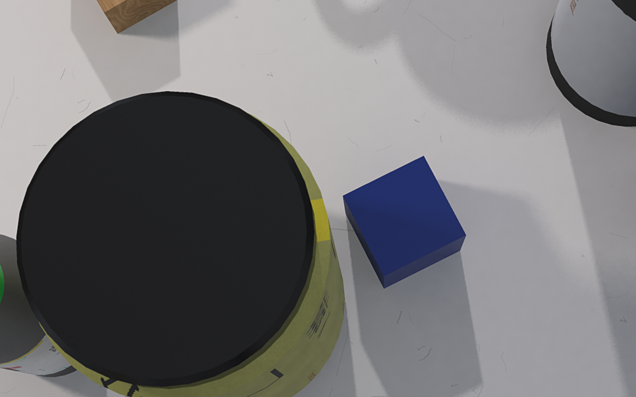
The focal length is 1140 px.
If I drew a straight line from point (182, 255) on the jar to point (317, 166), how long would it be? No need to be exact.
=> 17 cm.
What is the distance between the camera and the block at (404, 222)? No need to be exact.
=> 43 cm.
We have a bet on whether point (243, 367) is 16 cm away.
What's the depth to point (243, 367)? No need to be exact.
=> 32 cm.
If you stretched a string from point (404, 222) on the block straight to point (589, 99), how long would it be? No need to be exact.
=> 9 cm.
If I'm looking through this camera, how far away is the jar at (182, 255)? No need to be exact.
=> 31 cm.
